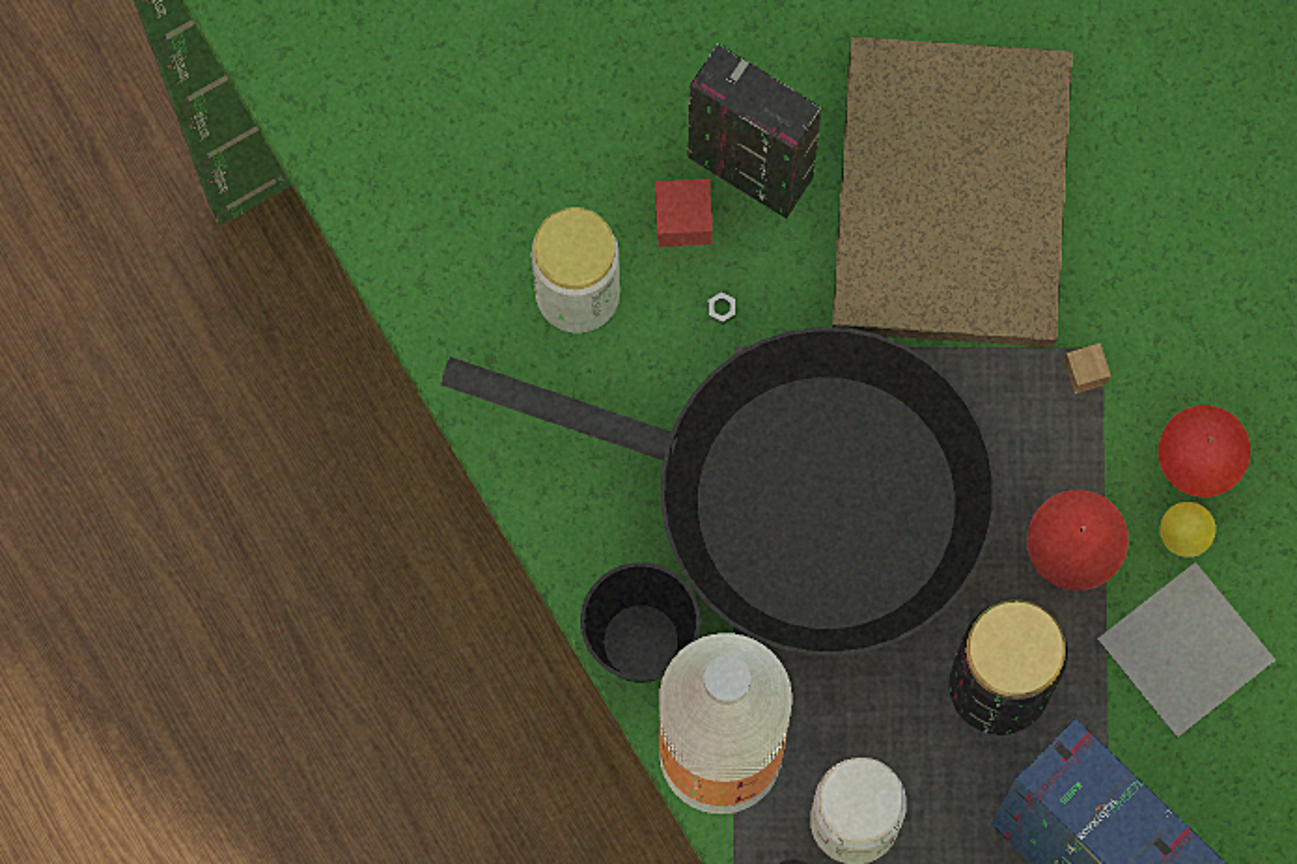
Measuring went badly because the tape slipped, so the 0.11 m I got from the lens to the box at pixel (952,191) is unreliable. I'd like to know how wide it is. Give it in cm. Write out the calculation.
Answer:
Distance ~ 313.3 cm
Edges: (842, 184), (1062, 199)
Size in the image = sqrt((1062 - 842)**2 + (199 - 184)**2) = 221 px
Focal length ~ 4310 px
Real size = distance * size in the image / focal length = 313.3 * 221 / 4310 = 16.1 cm
